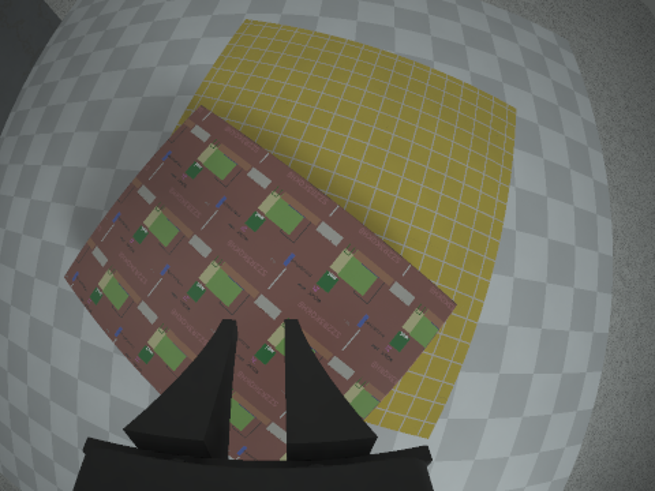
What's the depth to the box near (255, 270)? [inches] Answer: About 7.1 inches.
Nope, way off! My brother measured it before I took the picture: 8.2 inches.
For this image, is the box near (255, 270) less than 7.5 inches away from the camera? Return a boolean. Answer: False
